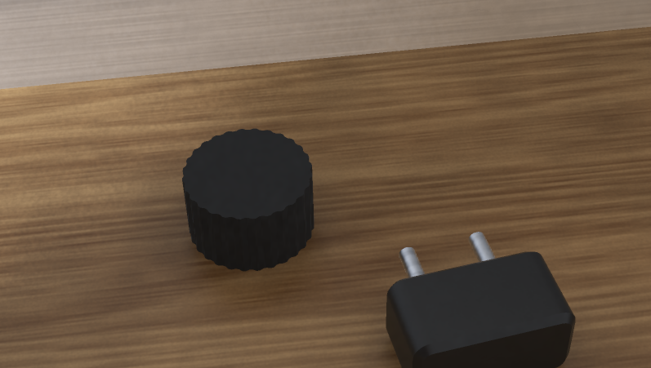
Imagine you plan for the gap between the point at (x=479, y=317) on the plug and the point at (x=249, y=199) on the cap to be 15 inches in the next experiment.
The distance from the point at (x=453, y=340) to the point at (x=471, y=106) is 4 inches.
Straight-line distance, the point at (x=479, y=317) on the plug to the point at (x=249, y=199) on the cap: 3 inches.
